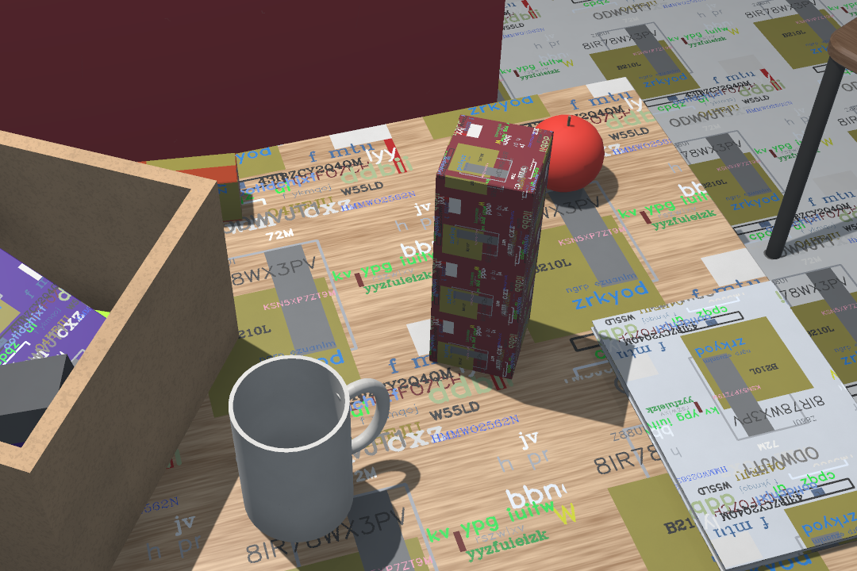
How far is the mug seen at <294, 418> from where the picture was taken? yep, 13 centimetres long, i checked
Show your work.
Actual size ≈ 13.0 cm (given)
Edge pixels: (265, 533), (323, 362)
Size in the image = sqrt((323 - 265)^2 + (533 - 362)^2) = 181 px
Focal length ≈ 1200 px
Depth = focal length * actual size / size in the image = 1200 * 13.0 / 181 = 86.2 cm
